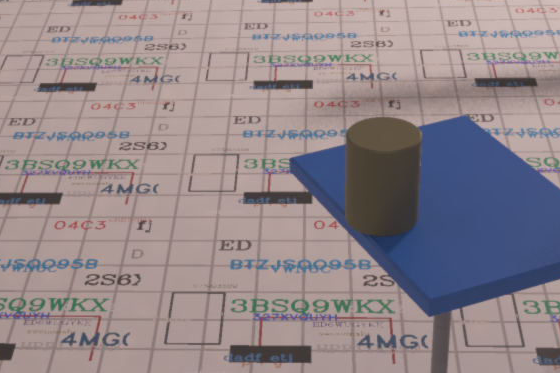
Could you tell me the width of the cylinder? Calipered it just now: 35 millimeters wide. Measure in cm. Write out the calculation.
Physical span = 3.5 cm (your figure)
So the width is 3.5 cm.
